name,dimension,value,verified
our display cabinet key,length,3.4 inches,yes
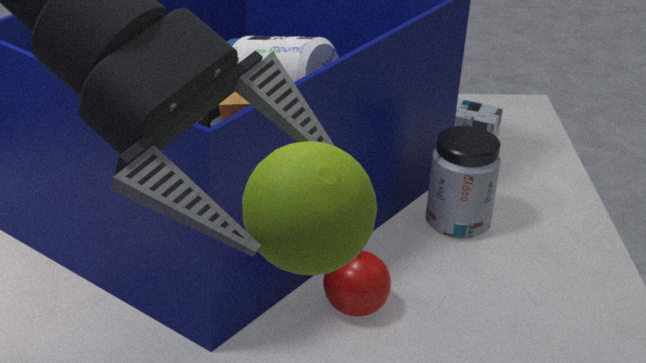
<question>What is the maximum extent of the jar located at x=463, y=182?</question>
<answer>It comes to about 4 inches.</answer>
